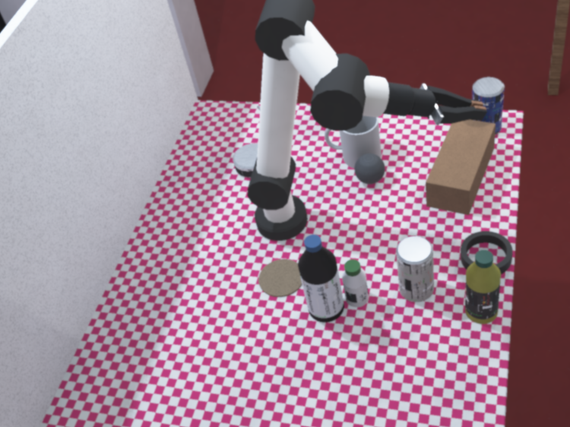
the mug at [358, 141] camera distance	165 centimetres
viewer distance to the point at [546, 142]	284.4 centimetres
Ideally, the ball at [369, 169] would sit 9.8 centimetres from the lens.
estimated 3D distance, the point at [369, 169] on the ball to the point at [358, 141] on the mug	6.9 centimetres
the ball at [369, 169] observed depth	162.6 centimetres
